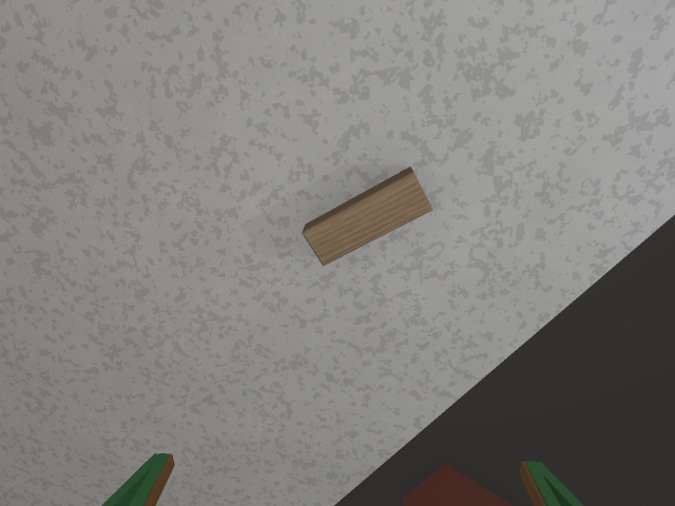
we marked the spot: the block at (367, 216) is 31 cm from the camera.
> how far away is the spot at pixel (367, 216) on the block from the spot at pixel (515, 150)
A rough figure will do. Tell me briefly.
13 cm
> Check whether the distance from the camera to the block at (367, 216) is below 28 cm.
No
